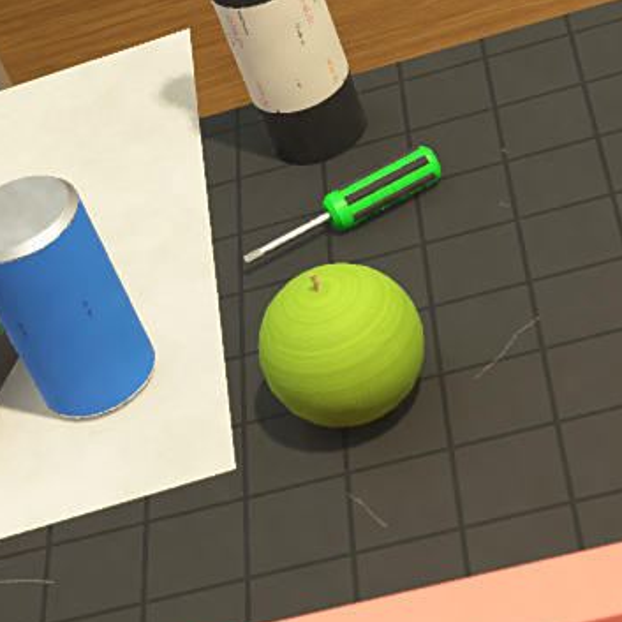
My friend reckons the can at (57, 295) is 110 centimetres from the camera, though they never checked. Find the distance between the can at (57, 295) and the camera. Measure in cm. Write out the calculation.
Real span ~ 13.3 cm
Edge pixels: (1, 185), (113, 409)
Apparent span = sqrt((113 - 1)**2 + (409 - 185)**2) = 250 px
Focal length ~ 1990 px
Distance from the camera = focal length * real span / apparent span = 1990 * 13.3 / 250 = 105.9 cm
